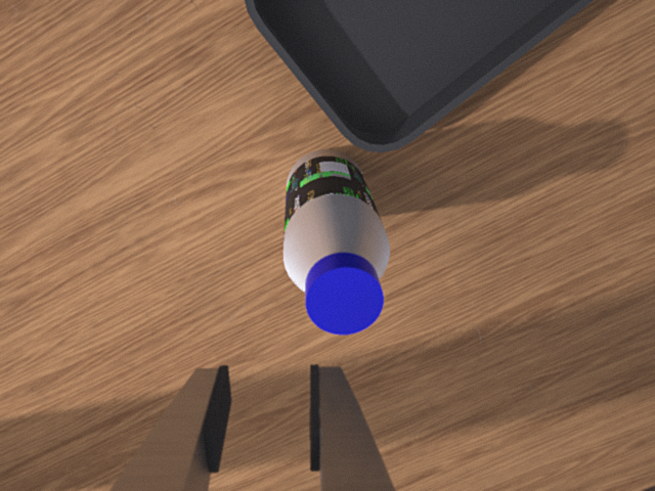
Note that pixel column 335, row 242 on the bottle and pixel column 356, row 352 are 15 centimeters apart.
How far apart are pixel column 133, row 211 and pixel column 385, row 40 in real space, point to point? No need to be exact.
It comes to 15 centimeters.
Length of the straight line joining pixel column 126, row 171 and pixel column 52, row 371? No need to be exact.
It comes to 13 centimeters.
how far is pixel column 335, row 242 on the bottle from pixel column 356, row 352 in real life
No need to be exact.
The stated value is 15 centimeters.
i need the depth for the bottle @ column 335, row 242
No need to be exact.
That's 17 centimeters.
